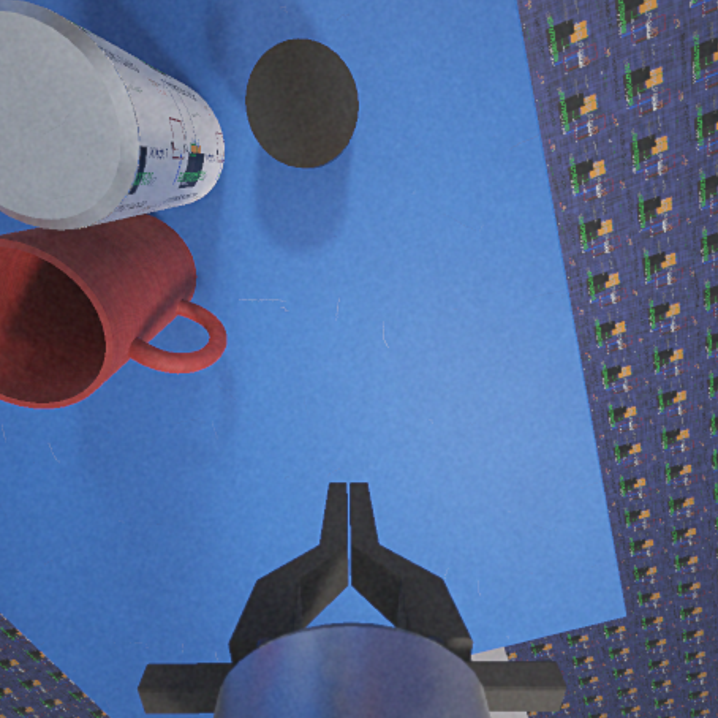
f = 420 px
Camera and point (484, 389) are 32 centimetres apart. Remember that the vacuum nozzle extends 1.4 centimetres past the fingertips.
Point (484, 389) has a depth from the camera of 32 centimetres.
